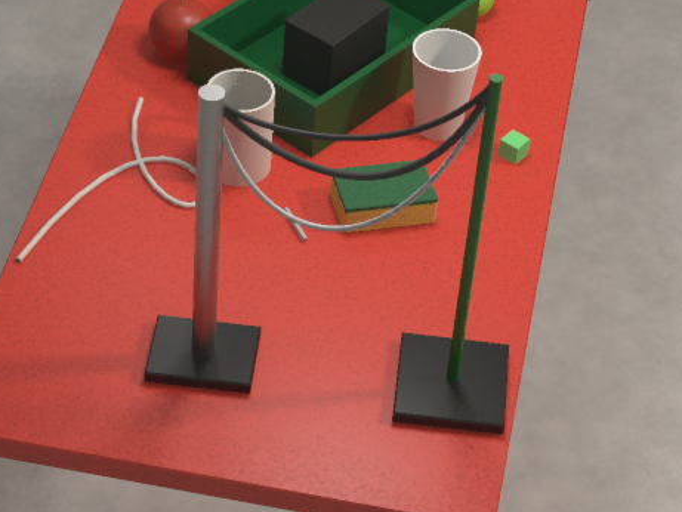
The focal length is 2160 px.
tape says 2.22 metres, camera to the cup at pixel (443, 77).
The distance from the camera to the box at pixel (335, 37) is 2.28 metres.
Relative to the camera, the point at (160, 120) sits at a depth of 2.28 metres.
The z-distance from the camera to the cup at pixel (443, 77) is 2.22 metres.
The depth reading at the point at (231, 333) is 2.04 metres.
